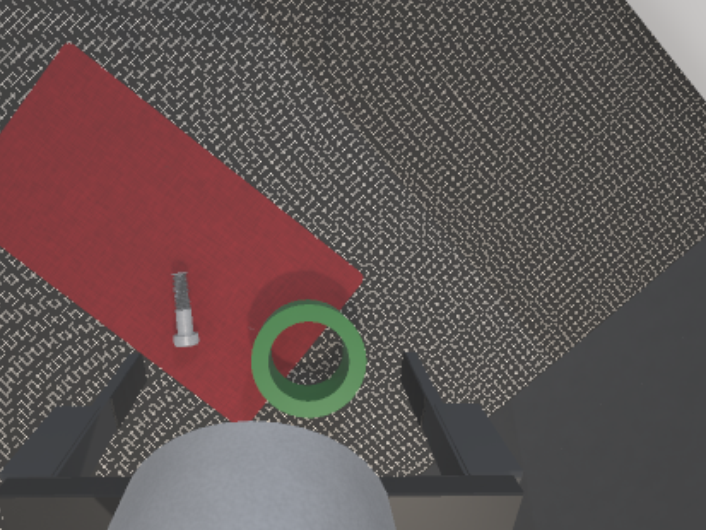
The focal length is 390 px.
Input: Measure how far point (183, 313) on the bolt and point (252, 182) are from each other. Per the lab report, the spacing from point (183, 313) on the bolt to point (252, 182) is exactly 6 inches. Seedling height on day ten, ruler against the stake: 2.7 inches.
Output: 6 inches.
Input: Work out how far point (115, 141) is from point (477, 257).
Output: 15.6 inches.
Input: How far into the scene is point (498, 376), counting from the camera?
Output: 17.4 inches.
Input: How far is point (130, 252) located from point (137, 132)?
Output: 4.8 inches.
